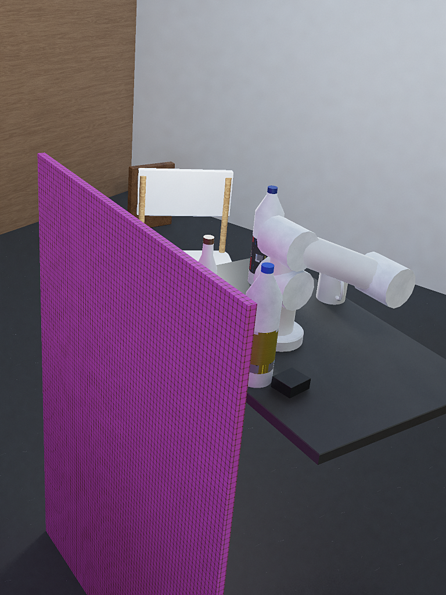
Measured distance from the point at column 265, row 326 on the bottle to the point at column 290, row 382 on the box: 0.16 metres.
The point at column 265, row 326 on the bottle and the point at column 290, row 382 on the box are 0.16 metres apart.
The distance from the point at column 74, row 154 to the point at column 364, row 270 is 3.44 metres.
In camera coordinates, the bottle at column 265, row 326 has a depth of 1.85 metres.
